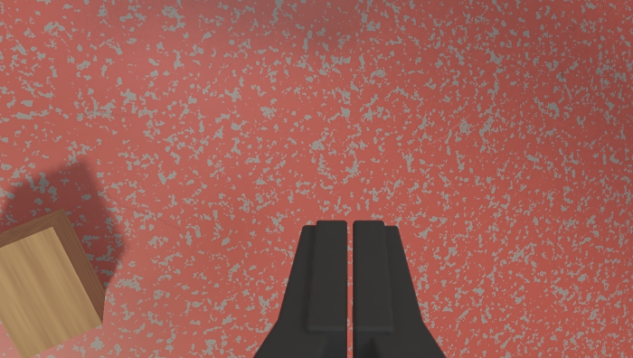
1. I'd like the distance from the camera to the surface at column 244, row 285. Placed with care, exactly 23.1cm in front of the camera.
23.1cm
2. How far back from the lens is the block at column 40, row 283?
17.6cm
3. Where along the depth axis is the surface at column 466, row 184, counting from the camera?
25.9cm
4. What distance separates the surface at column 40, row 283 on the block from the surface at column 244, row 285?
7.9cm
